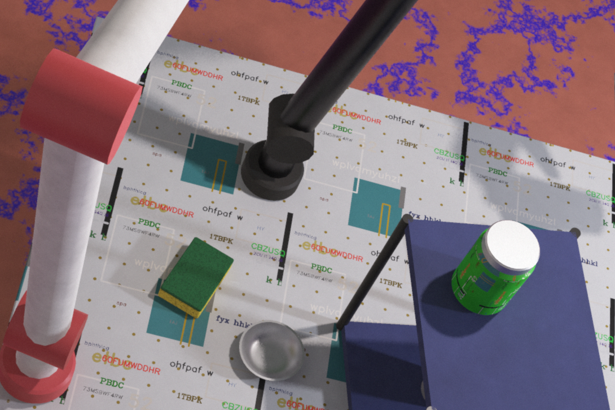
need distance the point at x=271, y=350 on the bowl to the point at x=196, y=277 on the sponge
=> About 0.14 m
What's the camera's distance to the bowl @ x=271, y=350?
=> About 1.98 m
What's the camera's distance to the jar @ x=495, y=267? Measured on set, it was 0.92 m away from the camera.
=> 0.92 m
